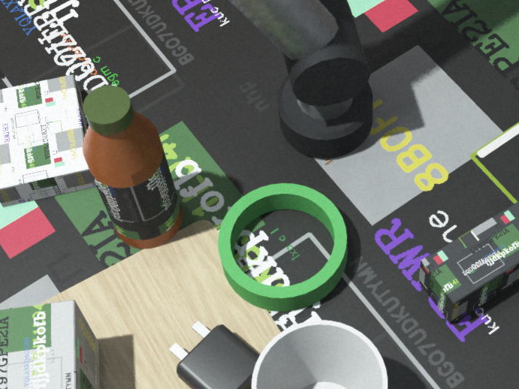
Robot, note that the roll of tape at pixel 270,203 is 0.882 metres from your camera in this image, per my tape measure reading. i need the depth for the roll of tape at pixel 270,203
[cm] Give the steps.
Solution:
Distance from the camera = 88.2 cm (your figure)
So the depth is 88.2 cm.
